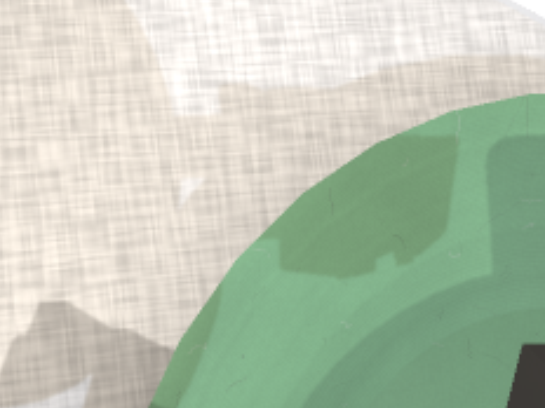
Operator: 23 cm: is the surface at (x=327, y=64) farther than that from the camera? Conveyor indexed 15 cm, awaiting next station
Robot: no
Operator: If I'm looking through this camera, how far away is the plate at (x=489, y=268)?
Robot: 16 cm or so.
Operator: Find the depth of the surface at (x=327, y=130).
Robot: The depth is 17 cm.
